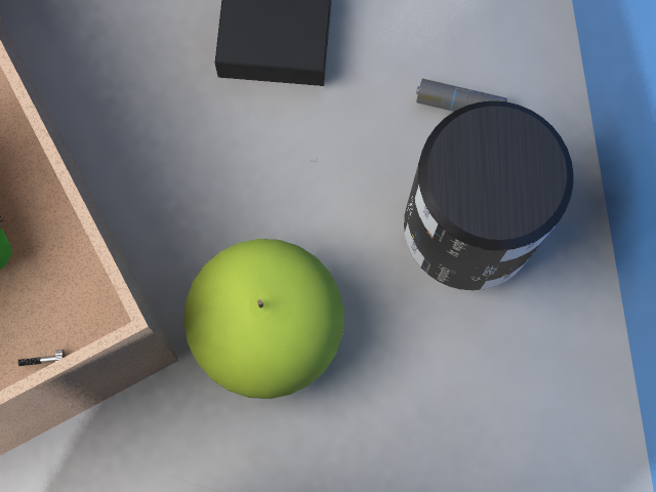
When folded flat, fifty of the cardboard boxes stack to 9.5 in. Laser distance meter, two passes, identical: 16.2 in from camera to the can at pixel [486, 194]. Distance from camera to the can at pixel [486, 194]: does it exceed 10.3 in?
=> Yep.
